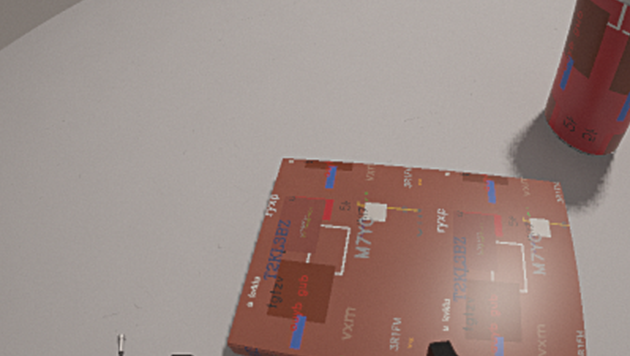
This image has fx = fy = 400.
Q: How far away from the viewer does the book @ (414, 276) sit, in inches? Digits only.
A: 7.4
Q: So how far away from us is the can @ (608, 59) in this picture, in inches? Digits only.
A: 7.5
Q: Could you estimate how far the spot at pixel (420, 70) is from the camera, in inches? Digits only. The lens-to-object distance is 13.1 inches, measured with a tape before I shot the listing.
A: 13.1
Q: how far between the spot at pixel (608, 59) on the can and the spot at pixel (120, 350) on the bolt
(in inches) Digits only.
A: 13.2
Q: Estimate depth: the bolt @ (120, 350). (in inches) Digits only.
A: 7.5
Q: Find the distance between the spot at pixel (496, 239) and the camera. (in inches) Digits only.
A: 8
